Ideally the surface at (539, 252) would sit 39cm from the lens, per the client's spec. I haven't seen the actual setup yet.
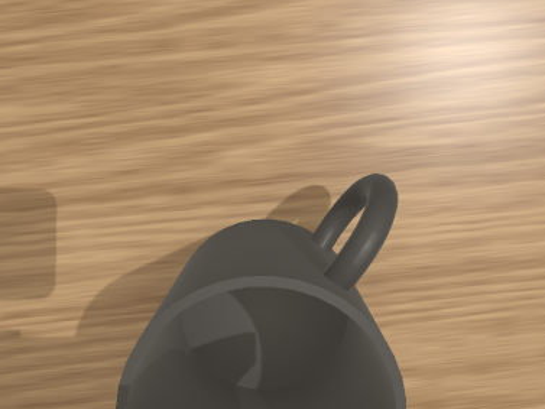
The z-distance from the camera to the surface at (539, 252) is 29cm.
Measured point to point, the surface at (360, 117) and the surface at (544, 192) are 9cm apart.
